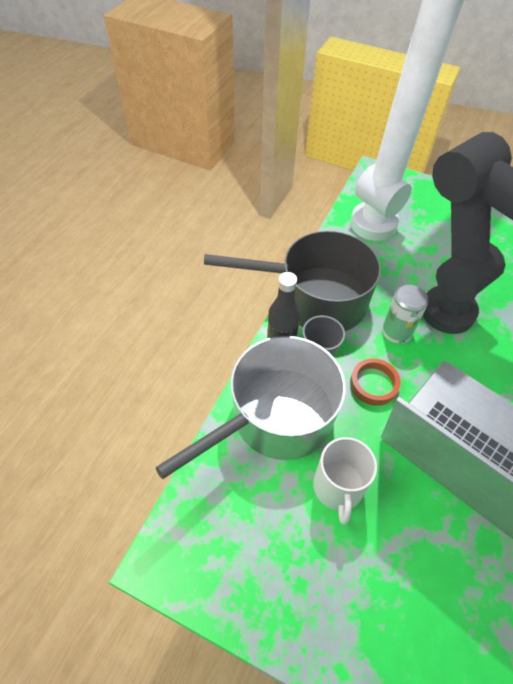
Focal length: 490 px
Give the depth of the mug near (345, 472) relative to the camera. ~89 cm
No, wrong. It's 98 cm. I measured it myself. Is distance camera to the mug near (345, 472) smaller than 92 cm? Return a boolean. False
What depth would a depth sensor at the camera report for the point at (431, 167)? ~278 cm
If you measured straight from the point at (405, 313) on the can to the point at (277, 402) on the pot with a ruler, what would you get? ~34 cm
